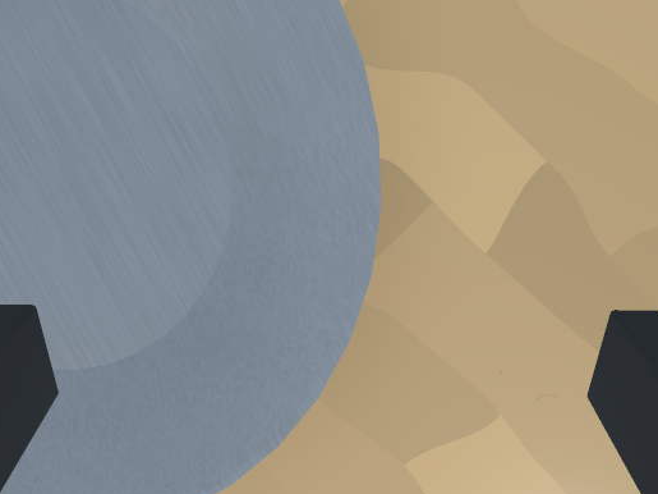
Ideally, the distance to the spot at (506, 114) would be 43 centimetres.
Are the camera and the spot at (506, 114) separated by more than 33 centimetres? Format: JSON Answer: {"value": false}
